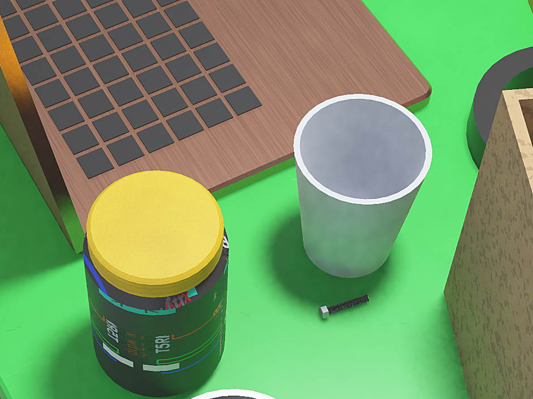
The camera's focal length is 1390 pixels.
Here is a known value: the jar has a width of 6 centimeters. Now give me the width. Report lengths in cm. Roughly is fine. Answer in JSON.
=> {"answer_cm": 6}
